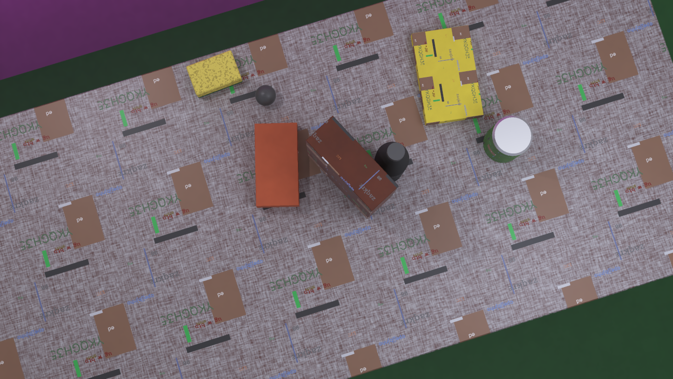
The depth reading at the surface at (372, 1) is 2.76 m.
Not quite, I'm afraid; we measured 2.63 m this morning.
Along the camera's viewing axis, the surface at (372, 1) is 2.63 m out.
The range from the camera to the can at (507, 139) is 1.65 m.
